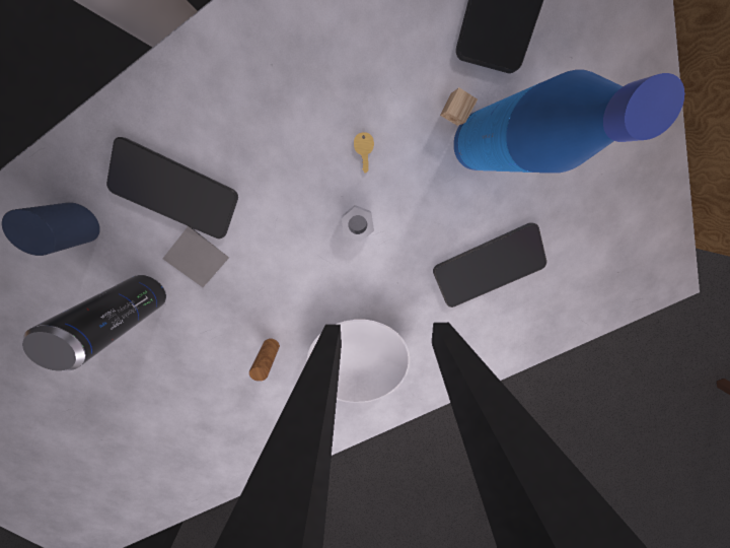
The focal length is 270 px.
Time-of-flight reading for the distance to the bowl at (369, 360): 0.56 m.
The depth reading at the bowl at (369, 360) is 0.56 m.
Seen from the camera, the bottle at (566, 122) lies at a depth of 0.22 m.
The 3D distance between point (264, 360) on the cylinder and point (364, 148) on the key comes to 0.39 m.
